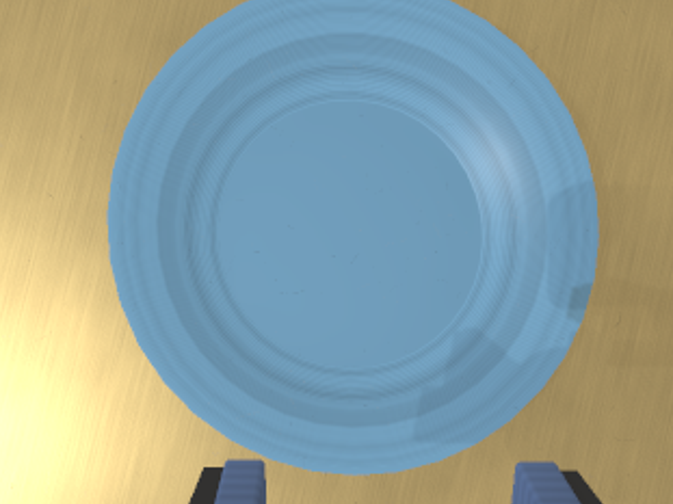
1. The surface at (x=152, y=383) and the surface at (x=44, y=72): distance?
I'd say 14.4 cm.
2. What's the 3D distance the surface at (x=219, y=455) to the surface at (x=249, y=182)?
approx 12.1 cm
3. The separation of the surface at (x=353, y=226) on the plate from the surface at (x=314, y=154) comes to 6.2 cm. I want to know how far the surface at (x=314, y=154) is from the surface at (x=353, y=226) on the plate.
You said it's 6.2 cm.
